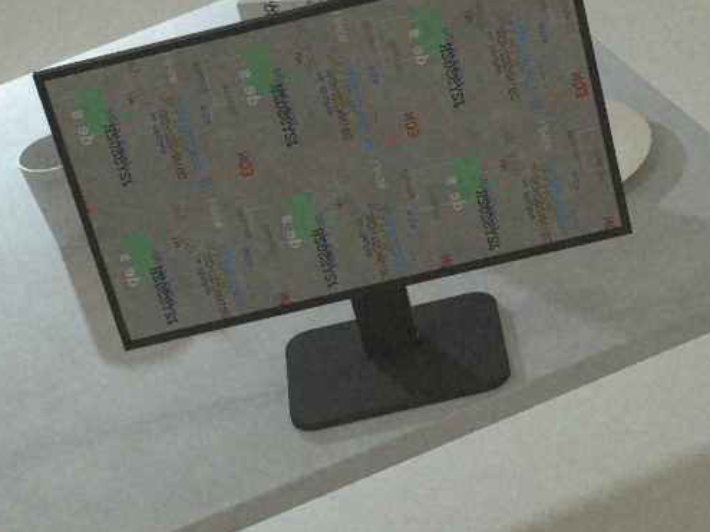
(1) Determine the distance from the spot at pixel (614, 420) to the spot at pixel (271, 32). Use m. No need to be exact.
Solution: roughly 1.3 metres
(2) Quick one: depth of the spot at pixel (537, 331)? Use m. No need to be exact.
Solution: roughly 2.6 metres
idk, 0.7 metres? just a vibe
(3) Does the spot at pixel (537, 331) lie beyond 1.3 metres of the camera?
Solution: yes
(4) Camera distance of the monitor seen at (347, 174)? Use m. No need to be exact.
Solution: roughly 2.5 metres
